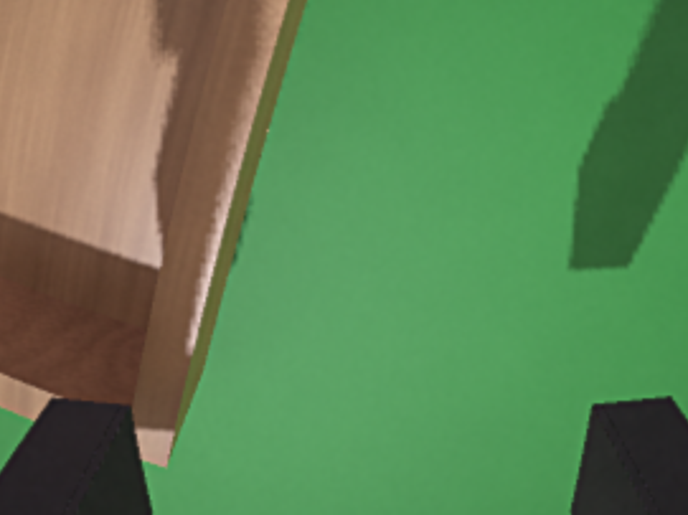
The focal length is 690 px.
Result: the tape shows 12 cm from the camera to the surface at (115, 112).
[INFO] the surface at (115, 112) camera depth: 12 cm
